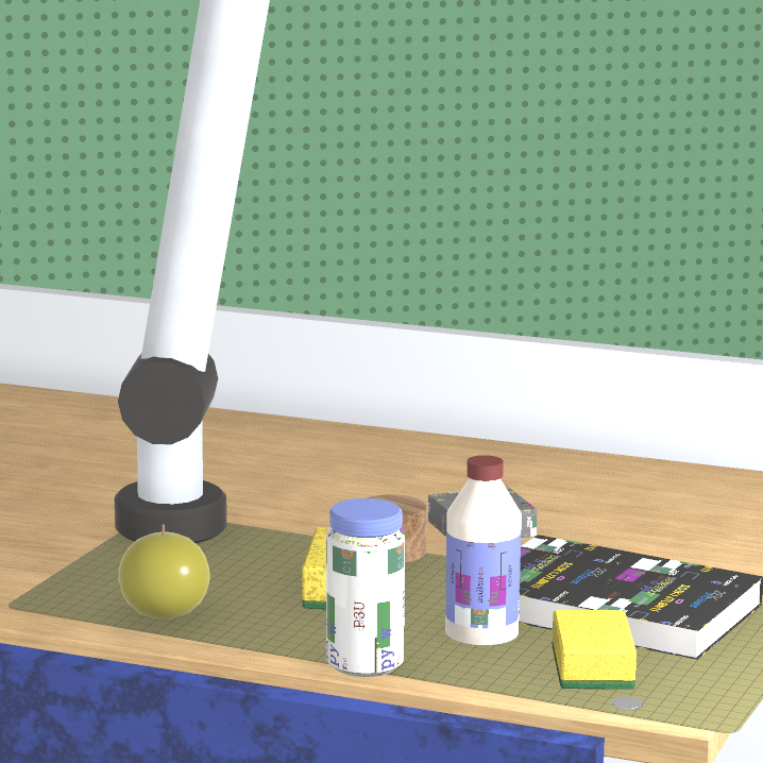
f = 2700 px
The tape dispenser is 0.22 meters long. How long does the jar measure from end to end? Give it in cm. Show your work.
Depth ≈ 219.1 cm
Endpoints: (365, 498), (365, 676)
Apparent size = 676 − 498 = 178 px
Real size = depth × apparent size / focal length = 219.1 × 178 / 2700 = 14.4 cm
